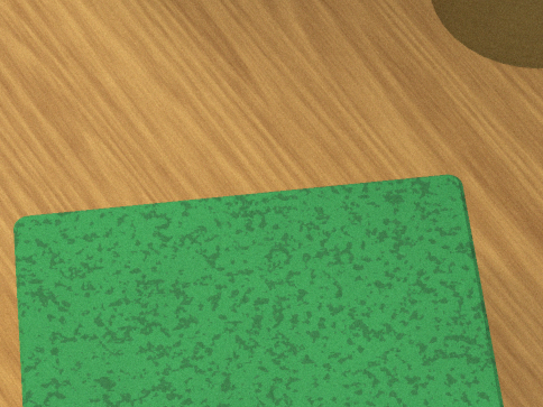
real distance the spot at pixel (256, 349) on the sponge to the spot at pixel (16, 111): 12 centimeters
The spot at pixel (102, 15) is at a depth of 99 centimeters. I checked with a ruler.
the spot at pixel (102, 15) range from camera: 99 centimeters
